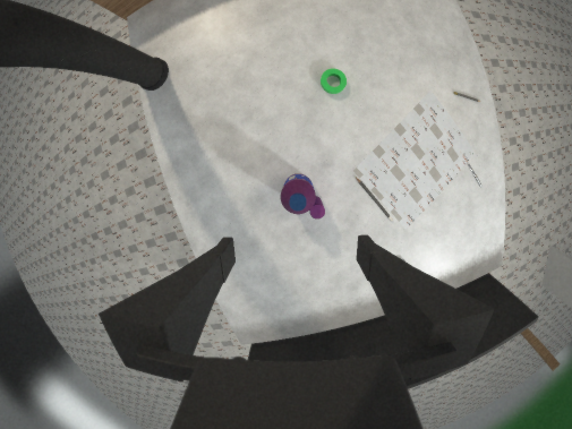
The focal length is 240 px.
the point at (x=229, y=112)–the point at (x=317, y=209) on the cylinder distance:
0.301 m.
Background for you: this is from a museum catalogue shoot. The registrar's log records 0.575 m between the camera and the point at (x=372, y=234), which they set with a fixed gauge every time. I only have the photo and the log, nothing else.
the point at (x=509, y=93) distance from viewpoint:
1.015 m.
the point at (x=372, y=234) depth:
0.575 m.
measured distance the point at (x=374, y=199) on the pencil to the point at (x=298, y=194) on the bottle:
0.231 m.
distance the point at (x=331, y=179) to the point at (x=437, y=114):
0.326 m.
